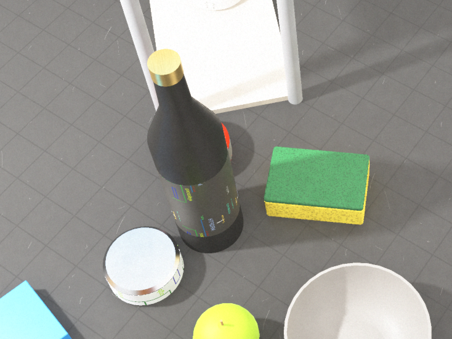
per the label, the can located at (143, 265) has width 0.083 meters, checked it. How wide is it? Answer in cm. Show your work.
Physical size = 8.3 cm, as given
There's nothing to calculate: the width is 8.3 cm.
